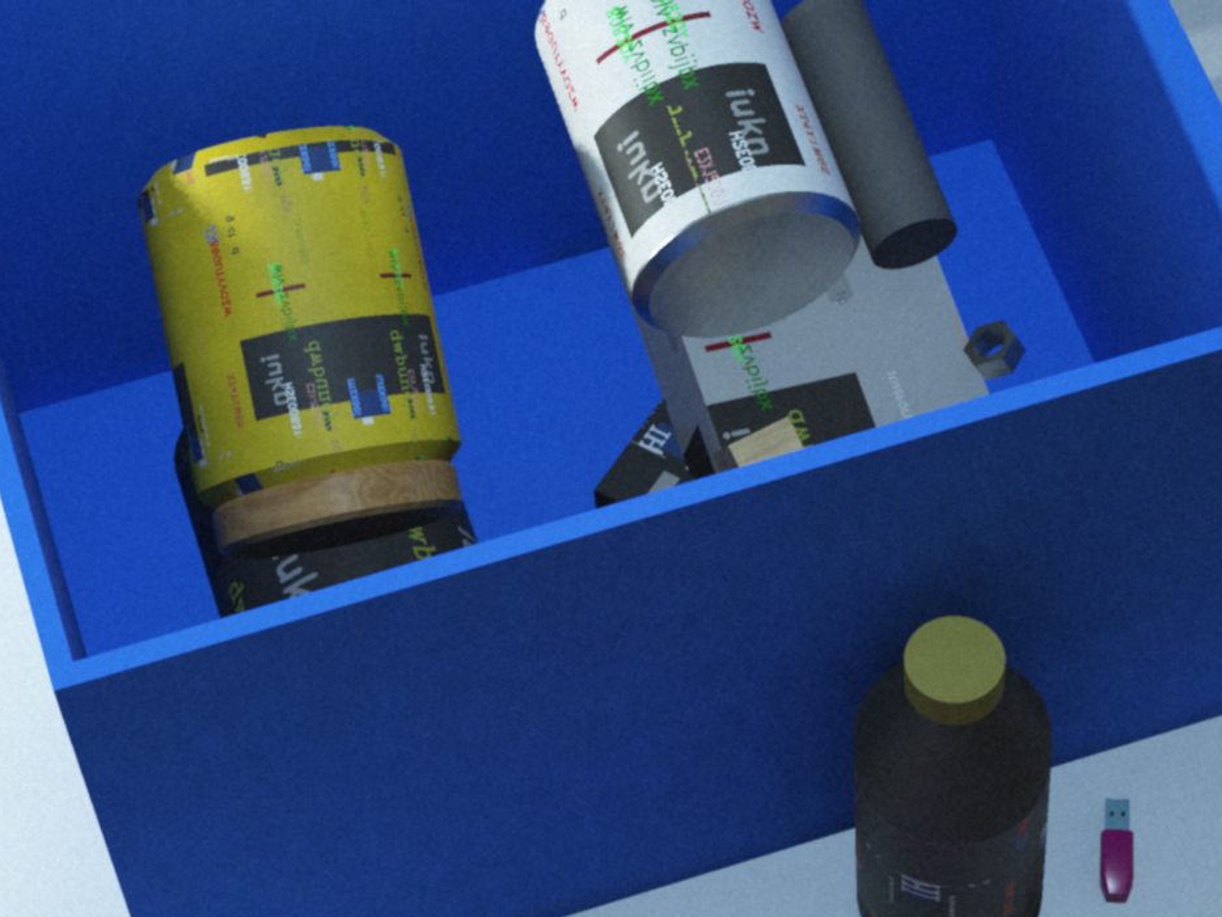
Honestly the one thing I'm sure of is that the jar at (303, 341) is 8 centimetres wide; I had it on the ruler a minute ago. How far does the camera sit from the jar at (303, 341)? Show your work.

True span = 8.0 cm (as stated)
Endpoints: (172, 367), (433, 313)
Span in pixels = sqrt((433 - 172)^2 + (367 - 313)^2) = 267 px
Focal length: about 4100 px
Depth = focal length * true span / span in pixels = 4100 * 8.0 / 267 = 122.8 cm
